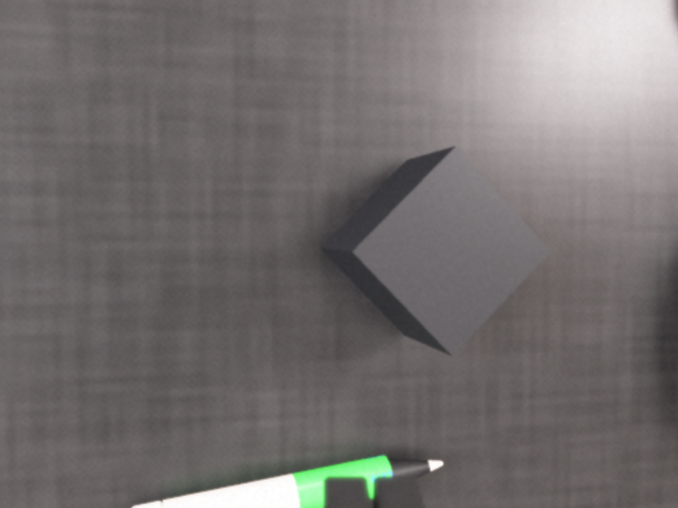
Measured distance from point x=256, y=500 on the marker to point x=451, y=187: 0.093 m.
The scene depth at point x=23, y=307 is 0.182 m.
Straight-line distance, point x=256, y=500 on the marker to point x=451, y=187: 0.093 m.
